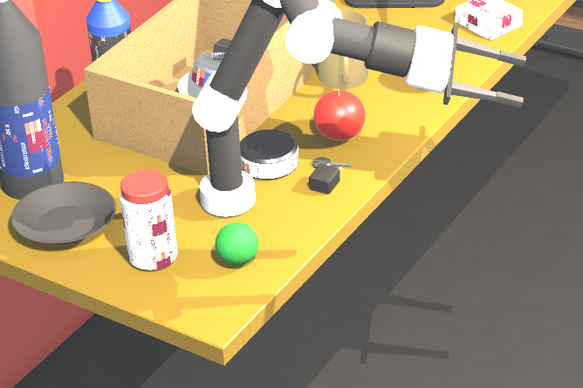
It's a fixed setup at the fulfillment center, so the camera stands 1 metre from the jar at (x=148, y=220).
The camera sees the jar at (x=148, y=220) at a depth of 1 metre.
